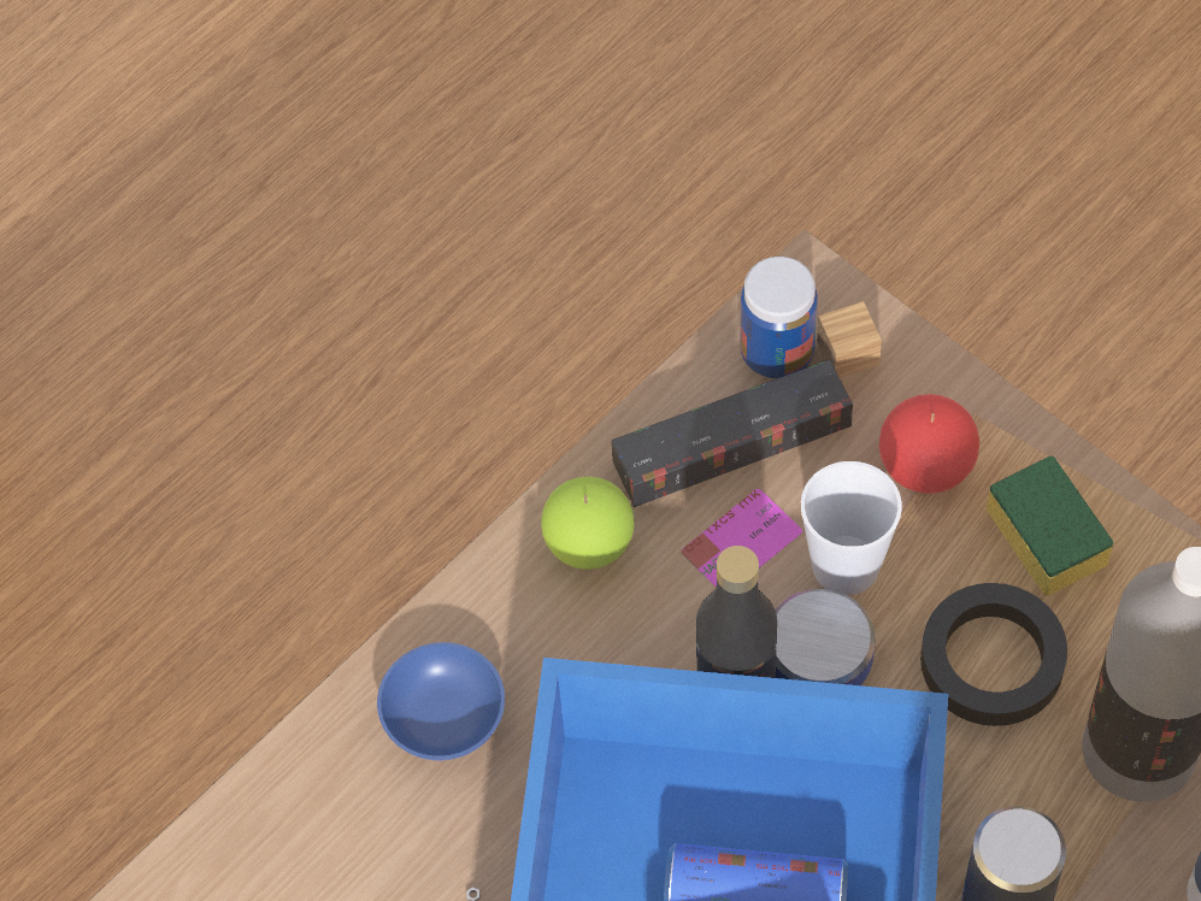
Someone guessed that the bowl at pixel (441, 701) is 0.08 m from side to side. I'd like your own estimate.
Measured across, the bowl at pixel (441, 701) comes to 0.1 m.
